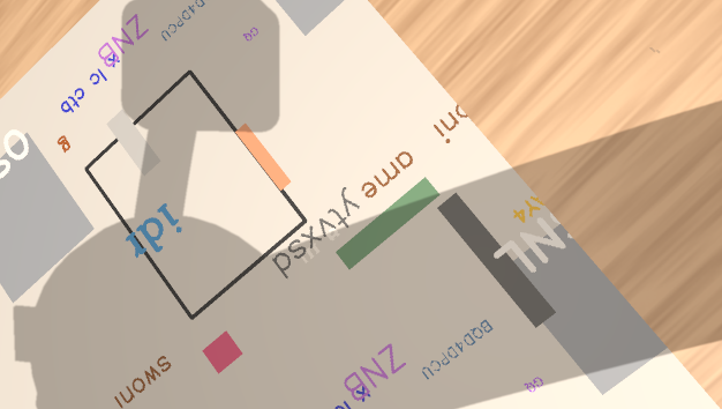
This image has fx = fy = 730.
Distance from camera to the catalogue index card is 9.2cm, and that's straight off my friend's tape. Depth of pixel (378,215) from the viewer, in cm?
22.9
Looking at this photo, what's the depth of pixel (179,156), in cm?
24.5
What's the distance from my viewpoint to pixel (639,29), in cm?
21.3
